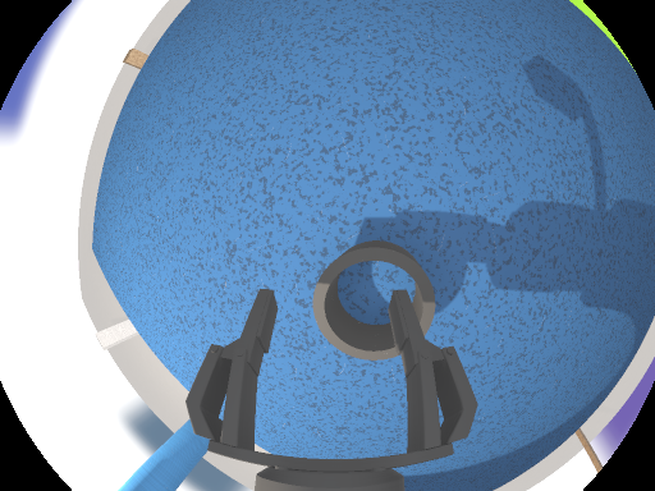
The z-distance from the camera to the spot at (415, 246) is 19 cm.
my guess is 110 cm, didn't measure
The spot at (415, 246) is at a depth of 19 cm.
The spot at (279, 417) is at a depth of 27 cm.
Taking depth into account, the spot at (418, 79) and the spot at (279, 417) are 48 cm apart.
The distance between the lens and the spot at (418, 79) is 17 cm.
